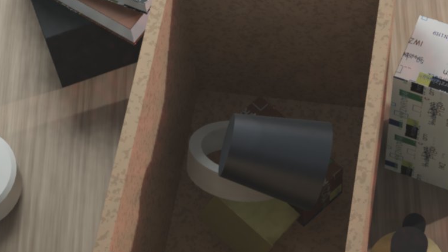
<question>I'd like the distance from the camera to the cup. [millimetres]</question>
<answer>1017 millimeters</answer>
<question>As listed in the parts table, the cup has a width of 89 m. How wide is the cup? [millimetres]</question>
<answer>89 m can't be right. It looks like about 89 millimeters.</answer>
